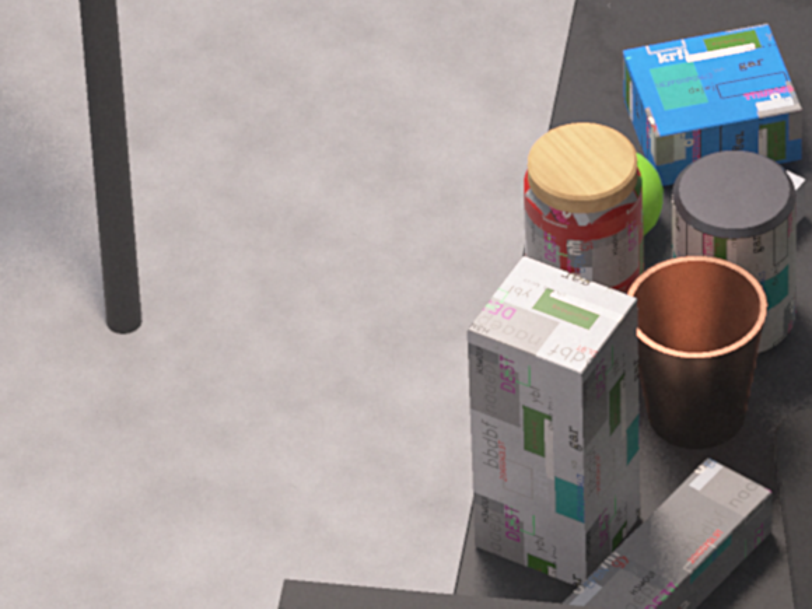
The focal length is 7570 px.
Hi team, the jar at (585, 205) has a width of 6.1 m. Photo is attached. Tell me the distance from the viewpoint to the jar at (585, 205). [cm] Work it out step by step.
6.1 m can't be right, so I'll go by the picture.
True span ≈ 7.0 cm
Edges: (524, 209), (641, 209)
Apparent span = 641 - 524 = 117 px
Distance = focal length * true span / apparent span = 7570 * 7.0 / 117 = 452.9 cm
